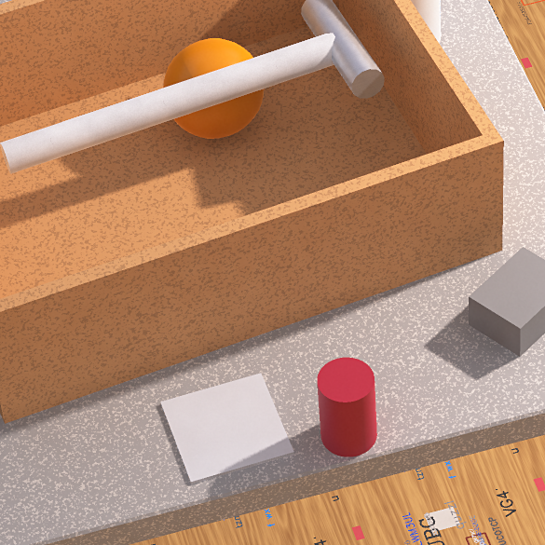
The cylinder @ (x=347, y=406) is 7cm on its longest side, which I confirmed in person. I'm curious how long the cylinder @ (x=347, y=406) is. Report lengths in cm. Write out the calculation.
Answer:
Actual span = 7.0 cm, as given
There's nothing to calculate: the length is 7.0 cm.
